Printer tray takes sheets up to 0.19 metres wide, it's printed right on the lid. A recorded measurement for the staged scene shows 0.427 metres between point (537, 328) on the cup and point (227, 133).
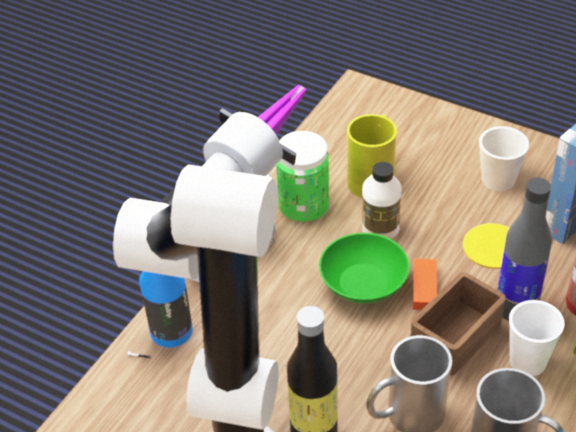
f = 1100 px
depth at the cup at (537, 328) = 1.23 metres
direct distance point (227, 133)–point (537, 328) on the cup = 0.427 metres
